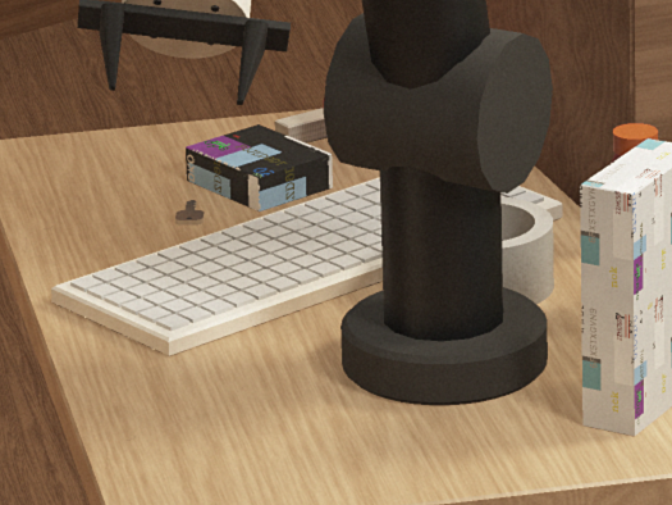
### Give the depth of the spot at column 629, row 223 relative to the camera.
2.92 m

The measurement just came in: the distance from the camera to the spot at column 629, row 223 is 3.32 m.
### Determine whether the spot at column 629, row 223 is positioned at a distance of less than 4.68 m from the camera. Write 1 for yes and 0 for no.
1

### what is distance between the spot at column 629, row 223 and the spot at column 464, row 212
0.15 m

